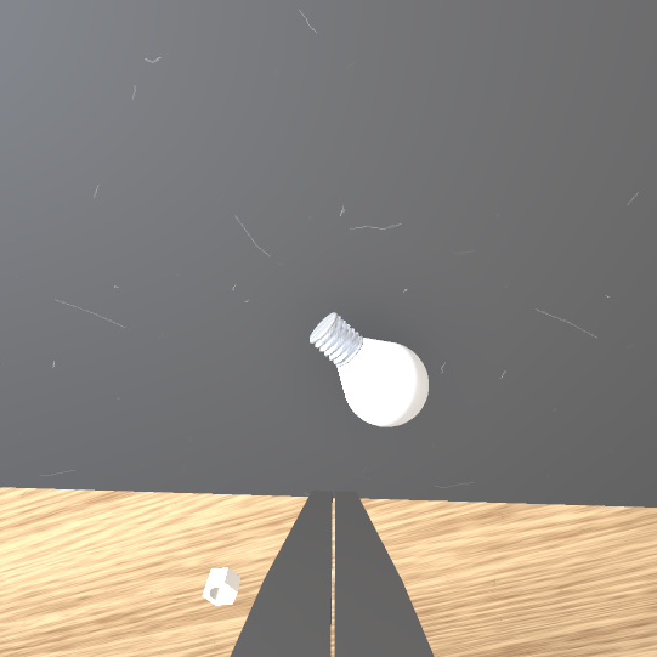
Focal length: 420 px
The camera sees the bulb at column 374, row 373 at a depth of 167 mm.
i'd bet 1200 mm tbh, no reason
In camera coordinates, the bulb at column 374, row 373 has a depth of 167 mm.
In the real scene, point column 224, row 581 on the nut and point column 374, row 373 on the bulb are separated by 176 mm, point to point.
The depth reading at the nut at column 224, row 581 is 247 mm.
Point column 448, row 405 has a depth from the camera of 208 mm.
